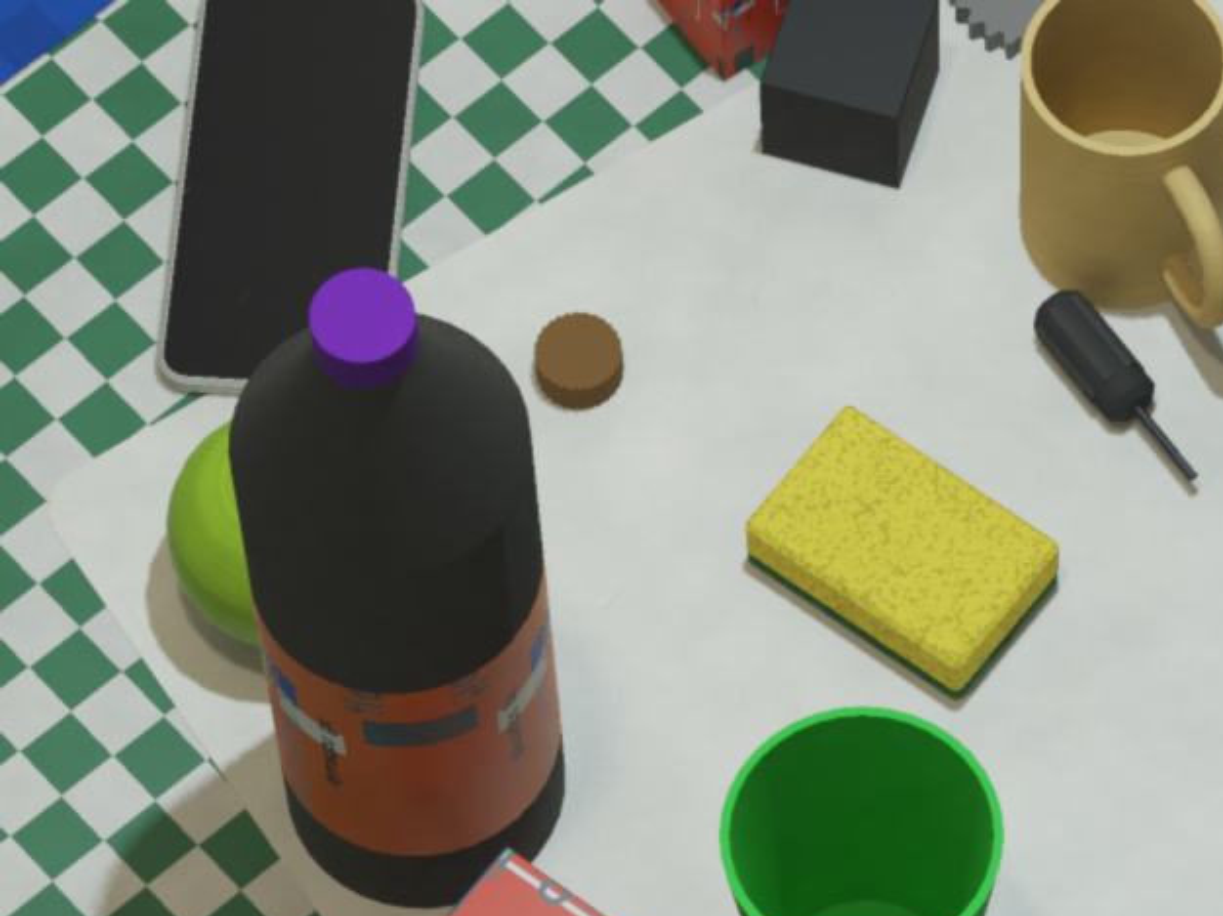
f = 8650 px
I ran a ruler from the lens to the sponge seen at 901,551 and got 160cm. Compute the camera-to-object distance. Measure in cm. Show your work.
Distance ≈ 160.0 cm, as given
There's nothing to calculate: the depth is 160.0 cm.
